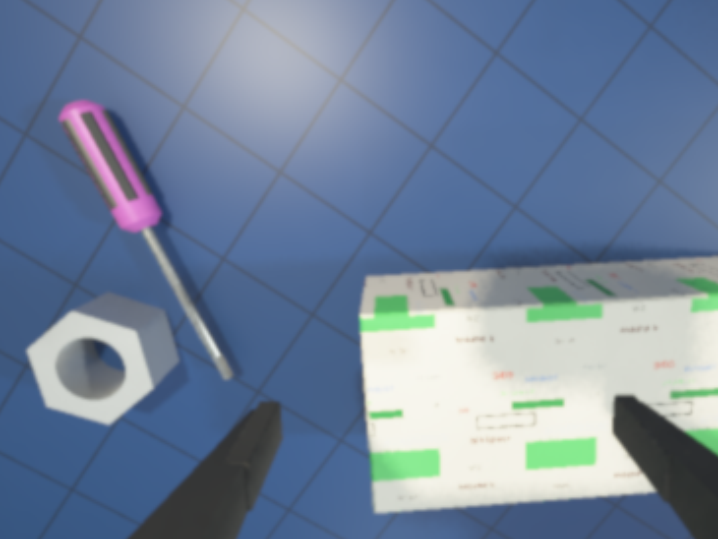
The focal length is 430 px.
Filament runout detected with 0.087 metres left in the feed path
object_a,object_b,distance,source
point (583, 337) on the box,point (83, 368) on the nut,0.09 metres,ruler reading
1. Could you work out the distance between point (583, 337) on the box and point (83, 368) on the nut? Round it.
0.09 metres
